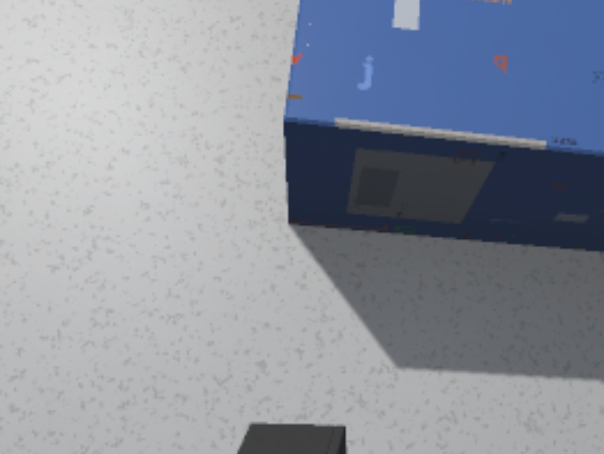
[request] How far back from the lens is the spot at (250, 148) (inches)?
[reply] 10.7in.
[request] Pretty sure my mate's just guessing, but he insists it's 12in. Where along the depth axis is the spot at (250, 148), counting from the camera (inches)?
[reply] 10.7in.
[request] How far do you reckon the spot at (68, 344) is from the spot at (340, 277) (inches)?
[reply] 3.1in.
